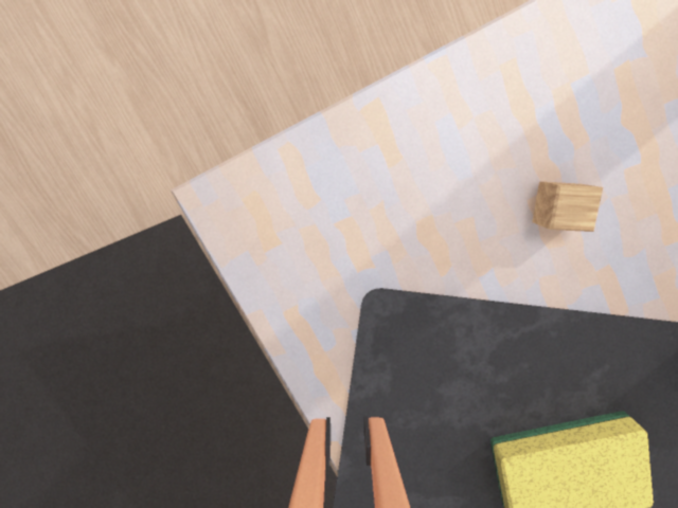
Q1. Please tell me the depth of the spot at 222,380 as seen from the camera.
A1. 93 centimetres

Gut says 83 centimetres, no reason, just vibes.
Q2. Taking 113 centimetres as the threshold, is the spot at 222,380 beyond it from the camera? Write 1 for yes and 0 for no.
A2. 0

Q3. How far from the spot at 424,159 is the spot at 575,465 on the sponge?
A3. 23 centimetres

